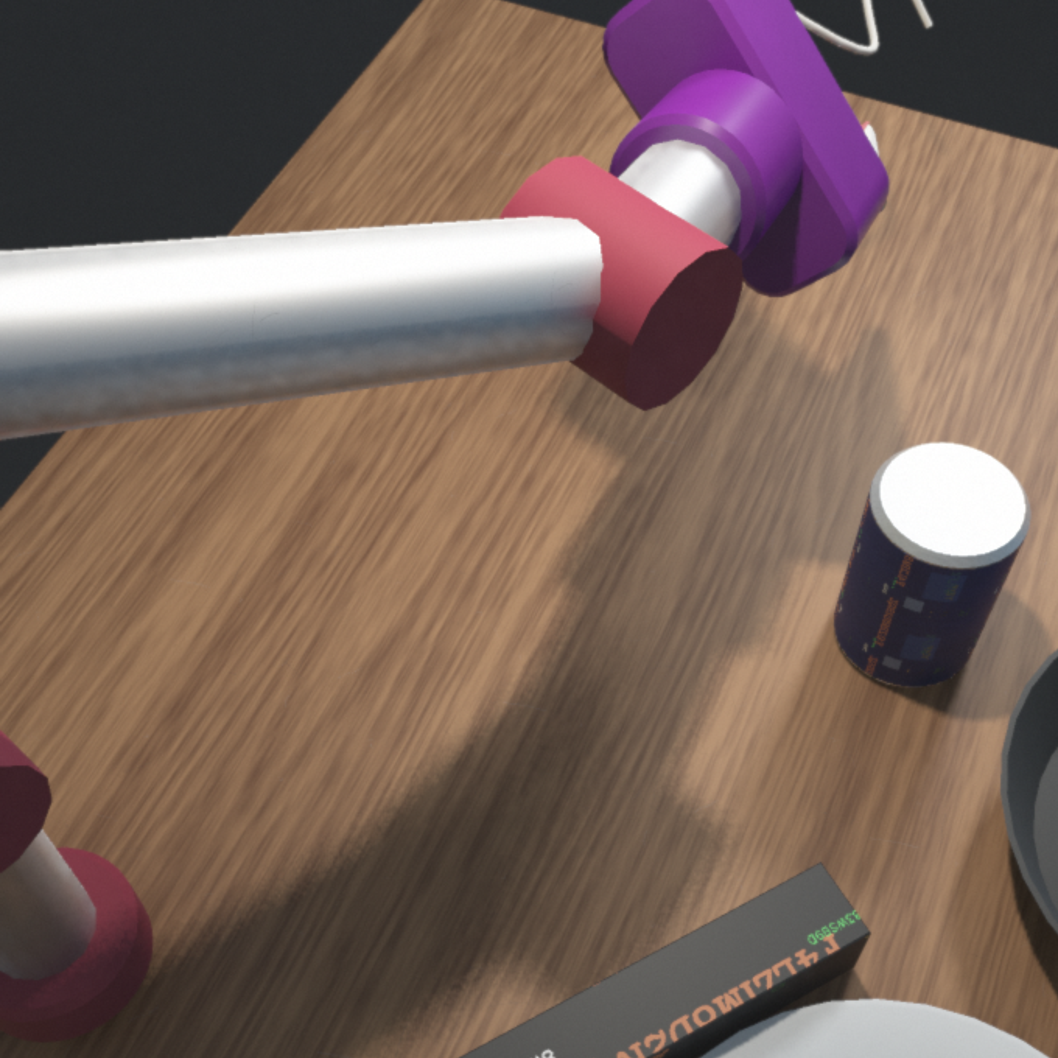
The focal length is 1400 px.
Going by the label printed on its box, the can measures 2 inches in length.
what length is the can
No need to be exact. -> 2 inches
